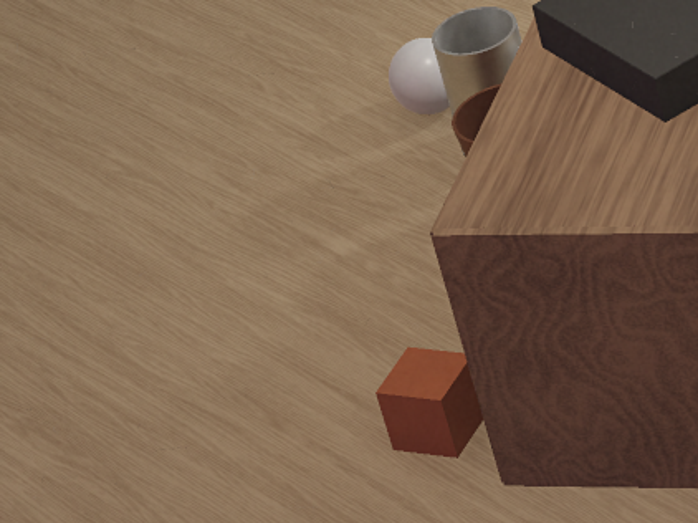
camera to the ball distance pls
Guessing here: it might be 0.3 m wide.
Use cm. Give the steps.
Real span: about 4.4 cm
Edges: (391, 85), (439, 72)
Span in the image = sqrt((439 - 391)^2 + (85 - 72)^2) = 50 px
Focal length: about 3740 px
Distance from the camera = focal length * real span / span in the image = 3740 * 4.4 / 50 = 329.1 cm
